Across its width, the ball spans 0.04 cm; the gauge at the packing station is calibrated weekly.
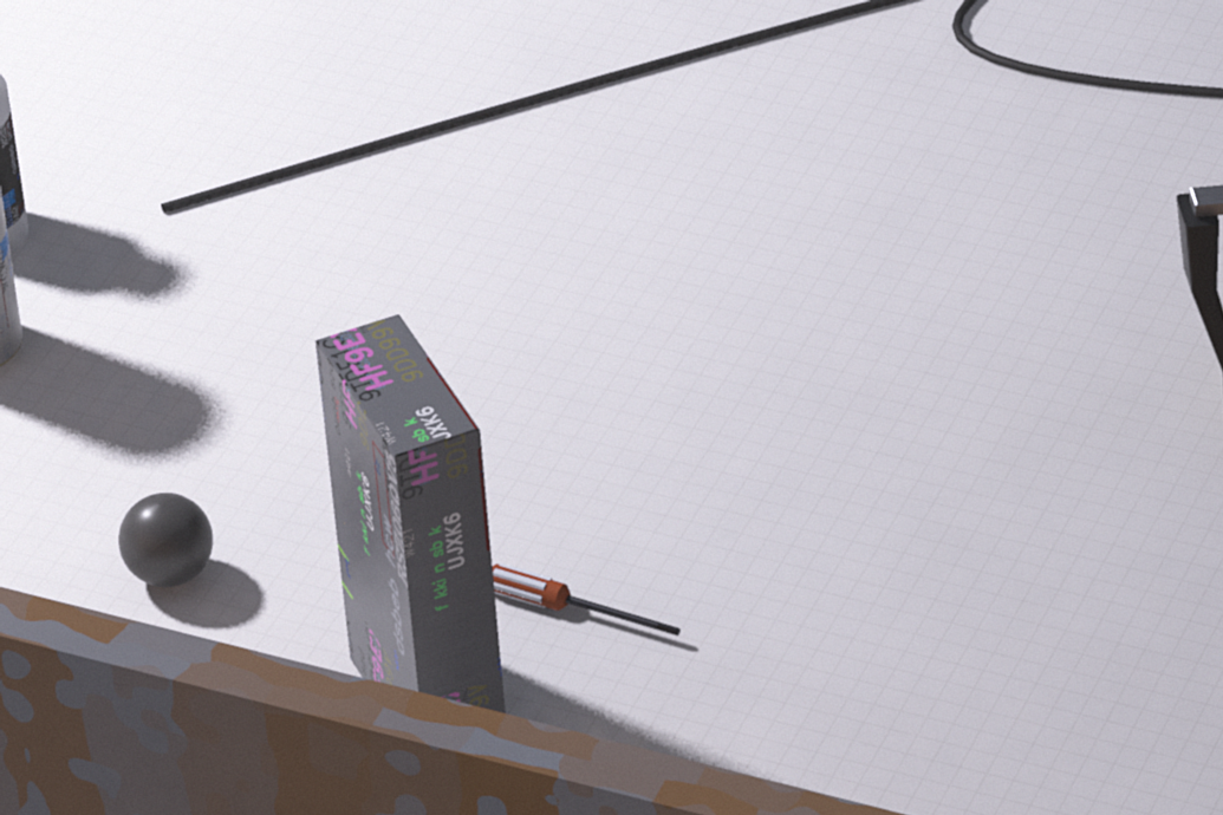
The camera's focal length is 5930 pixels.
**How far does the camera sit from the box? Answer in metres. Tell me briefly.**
Estimated at 2.49 m.

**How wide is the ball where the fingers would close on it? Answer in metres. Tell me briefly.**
It looks closer to 0.04 m, so I'd double-check that 0.04 cm.

